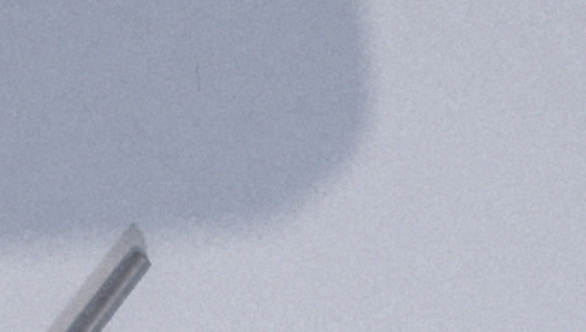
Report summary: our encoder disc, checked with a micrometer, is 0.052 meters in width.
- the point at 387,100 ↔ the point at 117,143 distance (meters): 0.078
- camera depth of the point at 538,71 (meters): 0.309
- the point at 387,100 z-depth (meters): 0.292
